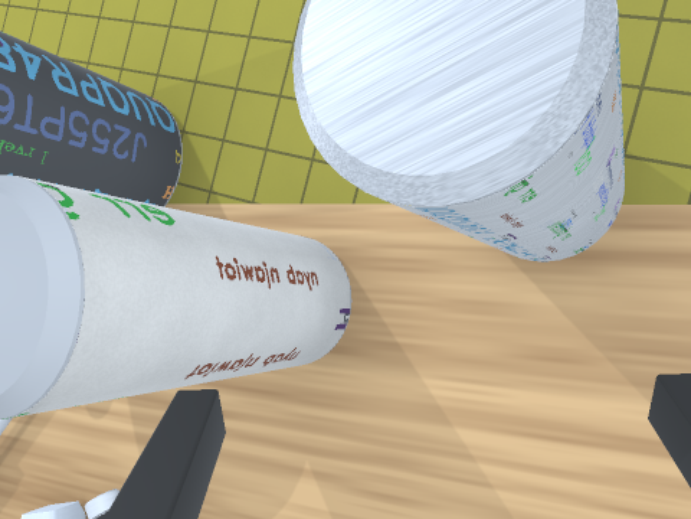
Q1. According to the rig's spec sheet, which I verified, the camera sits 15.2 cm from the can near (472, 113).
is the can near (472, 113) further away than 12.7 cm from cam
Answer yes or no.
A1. yes

